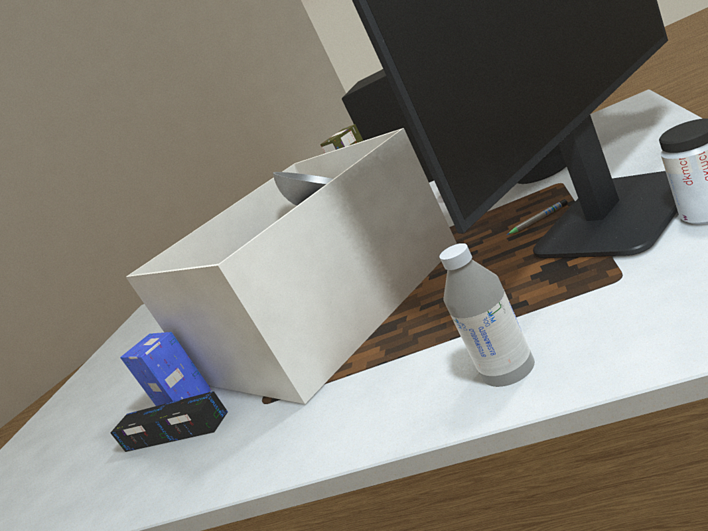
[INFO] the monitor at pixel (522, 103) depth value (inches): 27.1
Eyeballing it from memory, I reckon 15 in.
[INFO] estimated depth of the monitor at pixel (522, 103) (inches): 27.1
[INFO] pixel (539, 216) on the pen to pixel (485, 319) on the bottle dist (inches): 15.8
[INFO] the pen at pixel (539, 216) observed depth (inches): 36.6
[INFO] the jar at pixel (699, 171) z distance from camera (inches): 26.5
